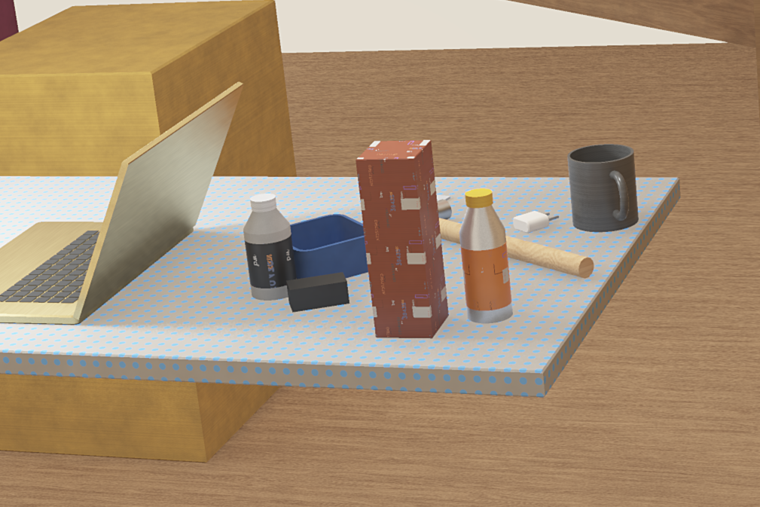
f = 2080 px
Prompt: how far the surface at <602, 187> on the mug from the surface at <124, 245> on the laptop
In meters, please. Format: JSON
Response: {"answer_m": 0.58}

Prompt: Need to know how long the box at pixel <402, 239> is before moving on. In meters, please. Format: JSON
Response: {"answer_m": 0.22}

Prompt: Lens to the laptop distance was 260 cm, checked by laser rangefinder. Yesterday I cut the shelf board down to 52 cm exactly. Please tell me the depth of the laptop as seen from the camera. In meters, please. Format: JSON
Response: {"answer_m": 2.6}

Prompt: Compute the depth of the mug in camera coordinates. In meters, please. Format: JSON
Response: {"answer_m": 2.65}

